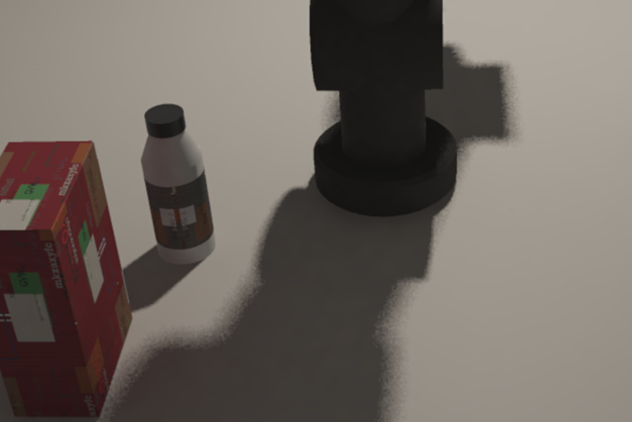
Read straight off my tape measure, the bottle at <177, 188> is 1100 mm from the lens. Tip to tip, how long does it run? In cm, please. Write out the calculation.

Distance = 110.0 cm, as given
Edges: (161, 104), (191, 262)
Apparent size = √((191 − 161)² + (262 − 104)²) = 161 px
Focal length ≈ 1140 px
Real size = distance × apparent size / focal length = 110.0 × 161 / 1140 = 15.5 cm
